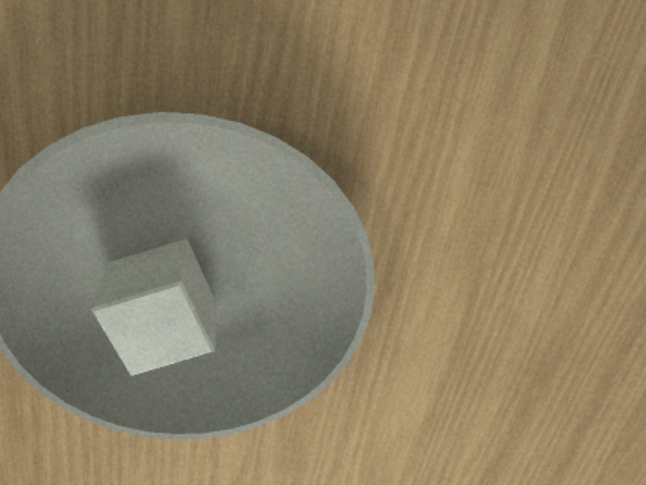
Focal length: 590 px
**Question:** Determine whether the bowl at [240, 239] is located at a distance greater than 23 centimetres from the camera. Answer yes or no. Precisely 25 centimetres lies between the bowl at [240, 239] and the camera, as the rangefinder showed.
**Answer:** yes

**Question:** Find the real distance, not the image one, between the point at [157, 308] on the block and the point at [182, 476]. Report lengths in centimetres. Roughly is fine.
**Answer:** 15

